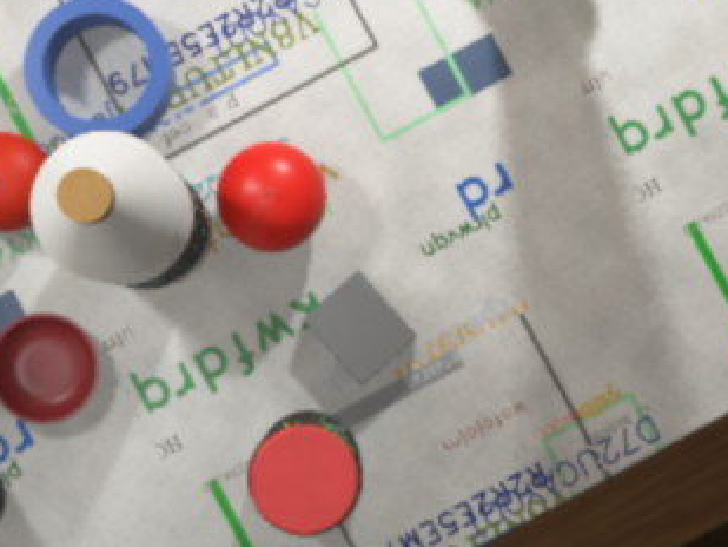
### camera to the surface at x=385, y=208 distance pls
115.7 cm

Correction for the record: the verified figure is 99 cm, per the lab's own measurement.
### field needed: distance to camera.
99 cm

